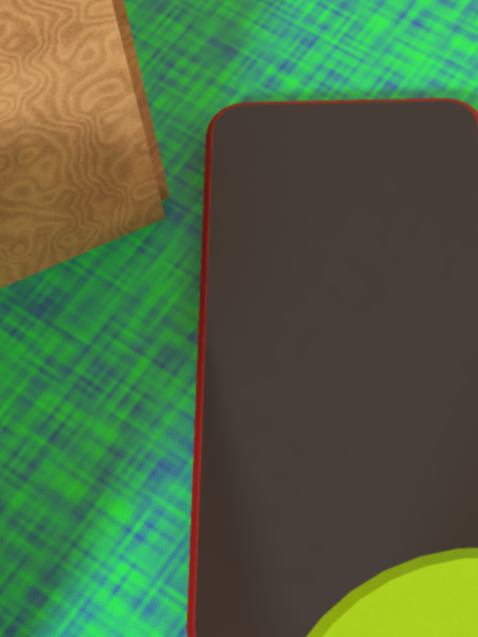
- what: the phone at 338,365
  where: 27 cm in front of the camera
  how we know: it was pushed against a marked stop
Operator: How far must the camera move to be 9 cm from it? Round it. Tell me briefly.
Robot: It works out to 18 cm.
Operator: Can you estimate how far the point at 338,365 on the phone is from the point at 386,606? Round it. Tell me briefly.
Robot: Straight line: 12 cm.
